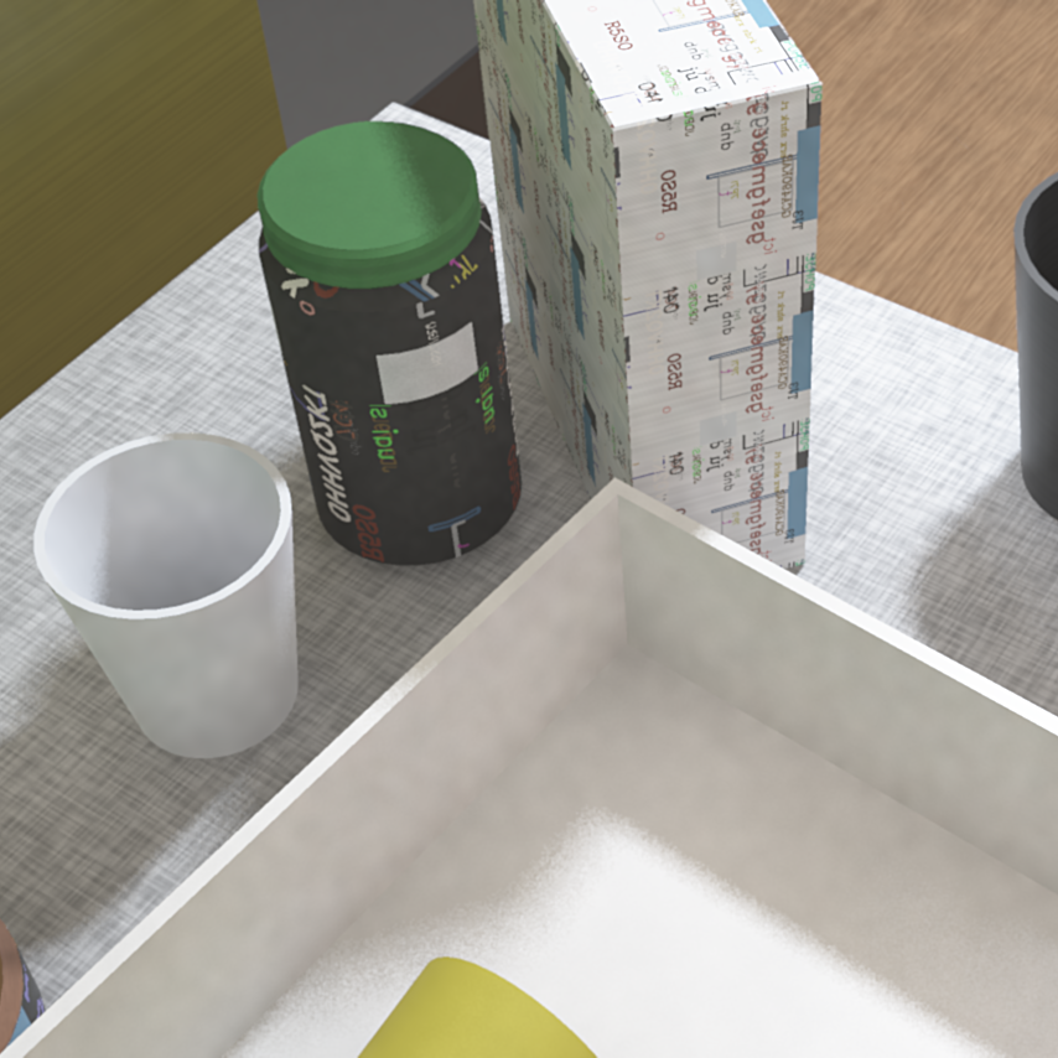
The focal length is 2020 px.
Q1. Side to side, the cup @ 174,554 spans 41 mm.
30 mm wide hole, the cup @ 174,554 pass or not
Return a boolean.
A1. false

